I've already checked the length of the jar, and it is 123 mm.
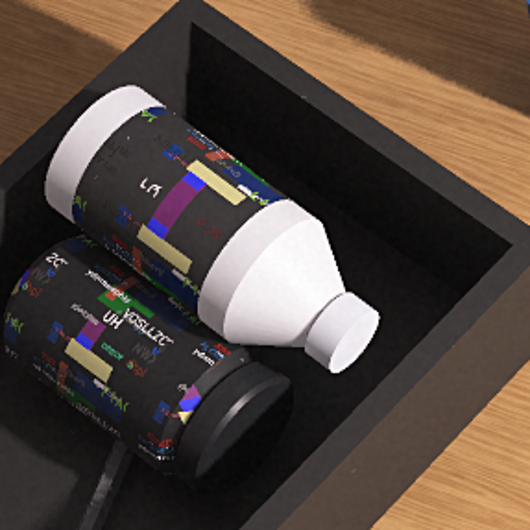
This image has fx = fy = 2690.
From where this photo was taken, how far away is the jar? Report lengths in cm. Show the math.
Physical size ≈ 12.3 cm (from the question)
Edge pixels: (18, 282), (271, 452)
Size in the image = sqrt((271 - 18)^2 + (452 - 282)^2) = 305 px
Depth = focal length * physical size / size in the image = 2690 * 12.3 / 305 = 108.5 cm
